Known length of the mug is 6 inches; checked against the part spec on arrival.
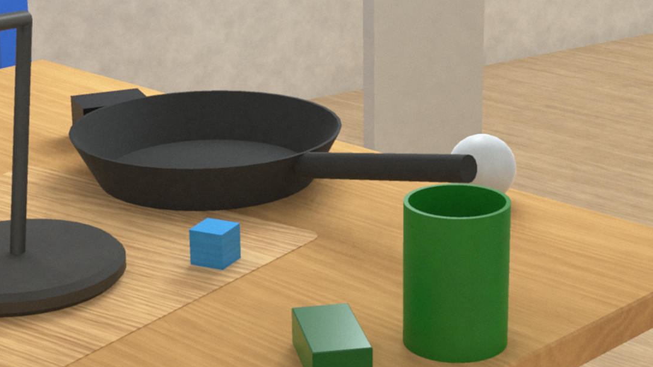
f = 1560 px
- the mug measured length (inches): 6
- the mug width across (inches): 3
